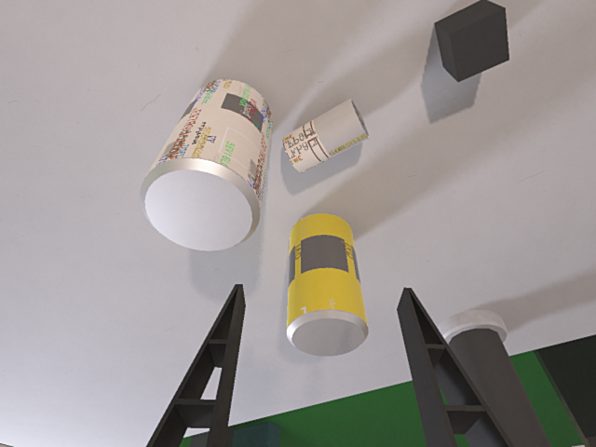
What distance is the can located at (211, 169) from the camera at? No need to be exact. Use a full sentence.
The can located at (211, 169) is at a depth of 7 in.

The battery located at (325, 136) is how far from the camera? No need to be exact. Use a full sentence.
The range from the camera to the battery located at (325, 136) is 10 in.

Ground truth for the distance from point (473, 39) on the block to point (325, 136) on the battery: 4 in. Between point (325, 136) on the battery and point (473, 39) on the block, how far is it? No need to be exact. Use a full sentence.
In the real scene, point (473, 39) on the block and point (325, 136) on the battery are separated by 4 in, point to point.

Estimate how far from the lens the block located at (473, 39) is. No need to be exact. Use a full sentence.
Relative to the camera, the block located at (473, 39) sits at a depth of 8 in.

